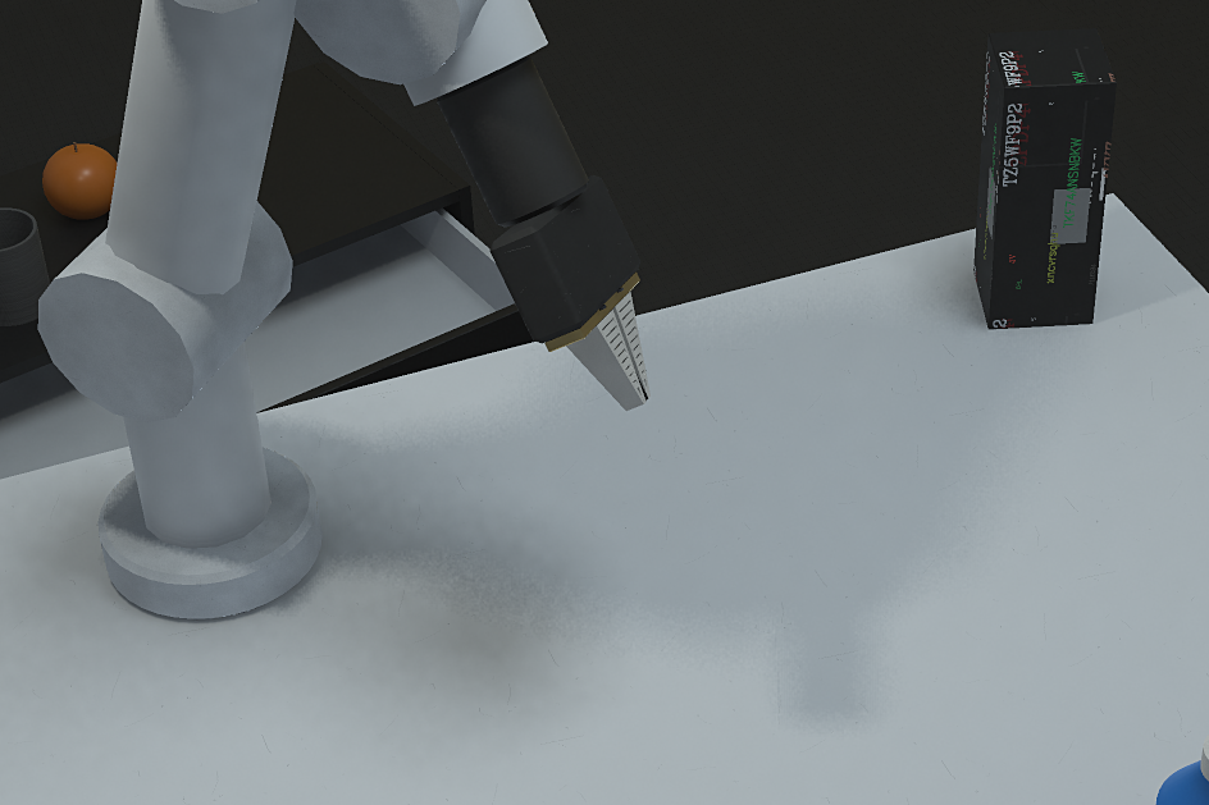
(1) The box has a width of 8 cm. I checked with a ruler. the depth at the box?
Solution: 161 cm
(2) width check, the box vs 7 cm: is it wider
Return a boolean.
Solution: True
